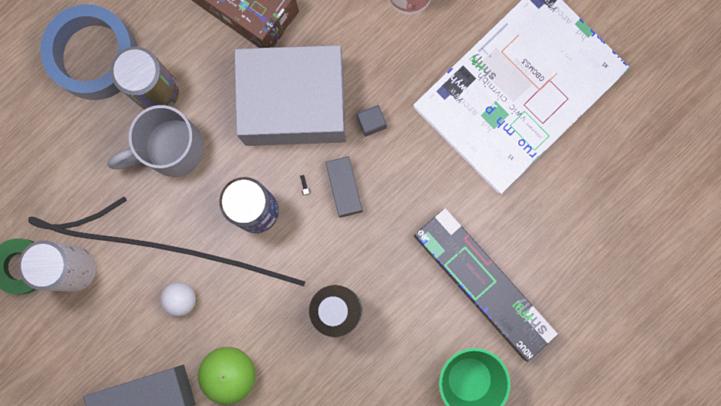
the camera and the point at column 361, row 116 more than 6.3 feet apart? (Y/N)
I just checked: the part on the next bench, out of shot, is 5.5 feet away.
N

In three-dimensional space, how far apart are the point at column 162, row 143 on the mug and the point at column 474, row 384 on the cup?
1.5 feet

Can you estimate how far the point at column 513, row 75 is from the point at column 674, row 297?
1 foot

